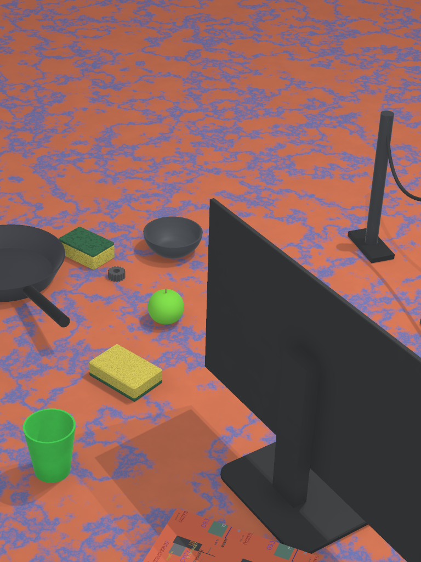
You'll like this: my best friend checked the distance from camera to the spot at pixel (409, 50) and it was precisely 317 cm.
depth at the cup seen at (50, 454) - 166 cm.
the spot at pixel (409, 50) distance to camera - 317 cm.
